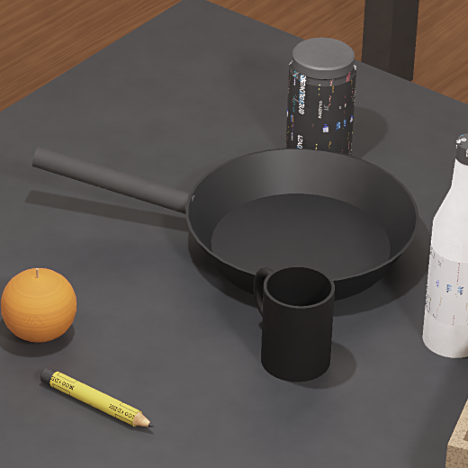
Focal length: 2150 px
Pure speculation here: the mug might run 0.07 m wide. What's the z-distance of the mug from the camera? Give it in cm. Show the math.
Real span ≈ 6.6 cm
Edges: (262, 323), (332, 323)
Apparent span = 332 - 262 = 70 px
Depth = focal length · real span / apparent span = 2150 · 6.6 / 70 = 202.7 cm
